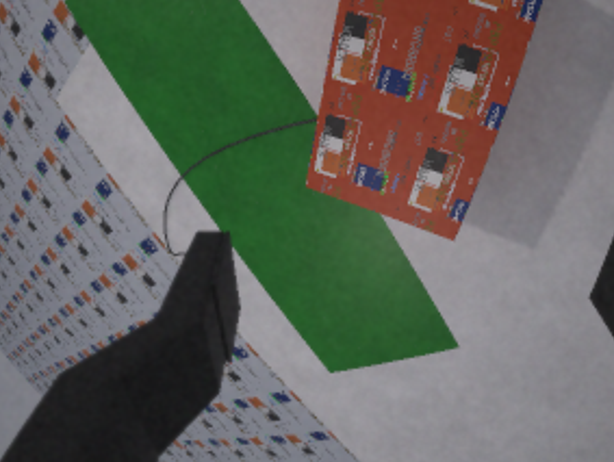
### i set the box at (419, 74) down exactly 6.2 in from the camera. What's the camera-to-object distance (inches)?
6.2 in.

